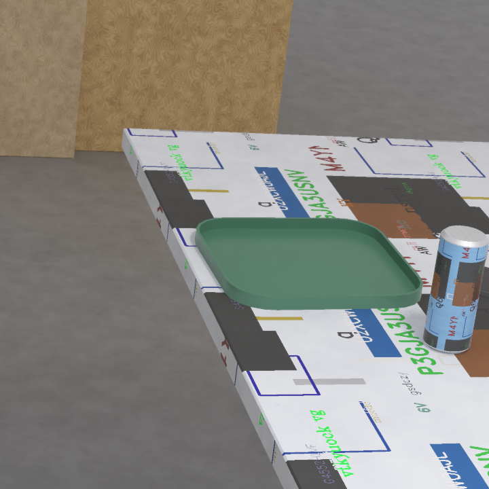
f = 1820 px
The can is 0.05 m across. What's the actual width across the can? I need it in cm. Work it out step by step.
Physical size ≈ 5.0 cm (as stated)
No estimate is needed, so the answer is 5.0 cm.
